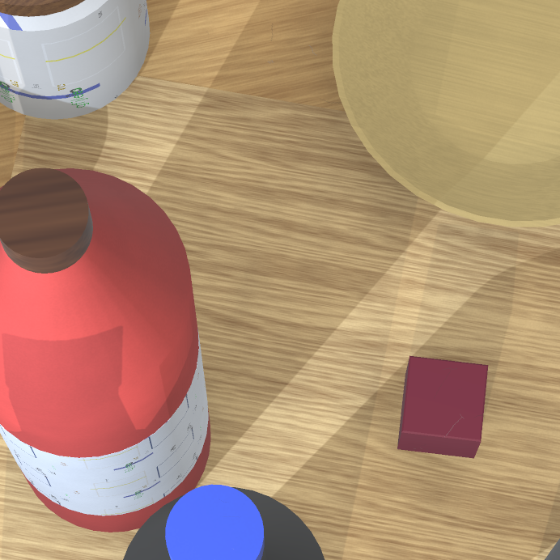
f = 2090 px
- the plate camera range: 1000 mm
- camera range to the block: 920 mm
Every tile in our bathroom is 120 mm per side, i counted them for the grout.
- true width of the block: 36 mm
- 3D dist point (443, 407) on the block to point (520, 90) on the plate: 172 mm
